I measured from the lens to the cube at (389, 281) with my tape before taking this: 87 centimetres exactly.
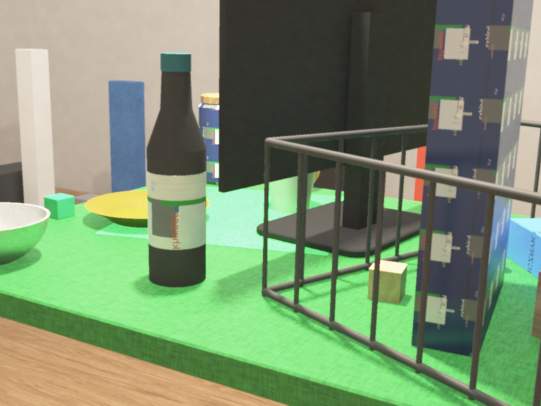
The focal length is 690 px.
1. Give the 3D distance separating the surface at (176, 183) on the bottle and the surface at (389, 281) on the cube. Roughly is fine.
30 centimetres
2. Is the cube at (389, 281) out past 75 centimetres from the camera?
Yes.
